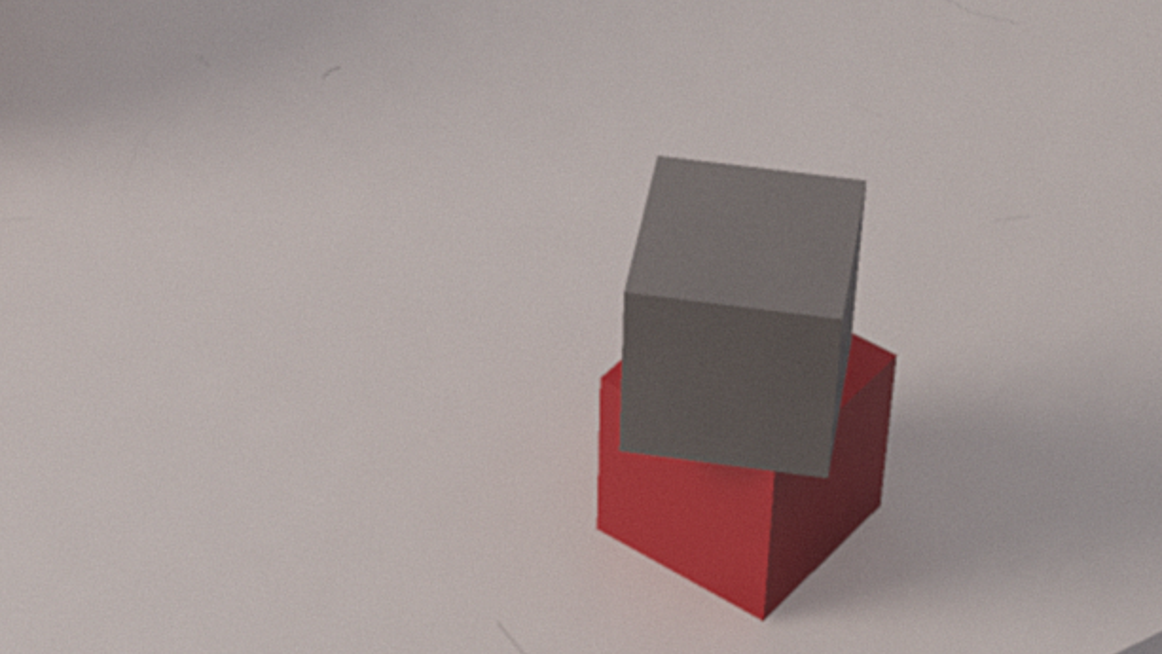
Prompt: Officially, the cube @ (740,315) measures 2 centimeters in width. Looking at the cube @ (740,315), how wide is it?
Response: 2 centimeters.

